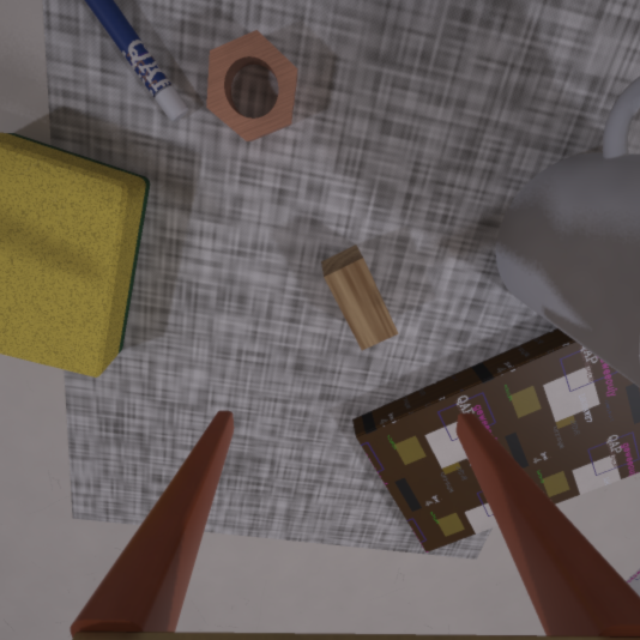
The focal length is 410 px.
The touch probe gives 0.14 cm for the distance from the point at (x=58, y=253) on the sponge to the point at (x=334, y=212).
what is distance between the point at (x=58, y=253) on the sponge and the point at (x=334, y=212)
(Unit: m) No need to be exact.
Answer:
Roughly 0.14 meters. The 0.14 cm figure must have the wrong number or unit.
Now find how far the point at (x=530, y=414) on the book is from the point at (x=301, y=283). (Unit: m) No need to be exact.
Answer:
They're about 0.17 meters apart.
